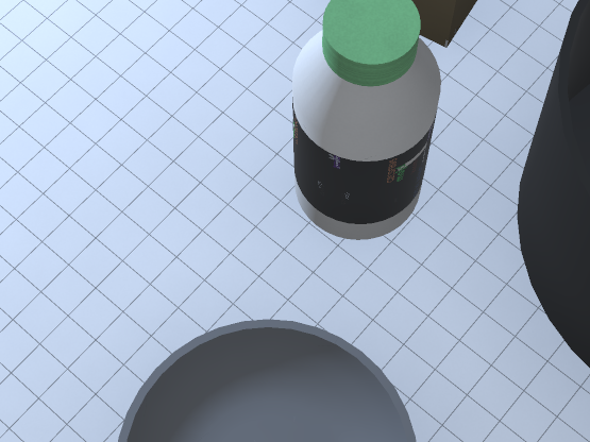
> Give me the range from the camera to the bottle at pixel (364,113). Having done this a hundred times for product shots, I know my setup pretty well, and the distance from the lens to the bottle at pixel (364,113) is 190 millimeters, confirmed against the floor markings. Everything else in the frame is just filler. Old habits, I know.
190 millimeters.
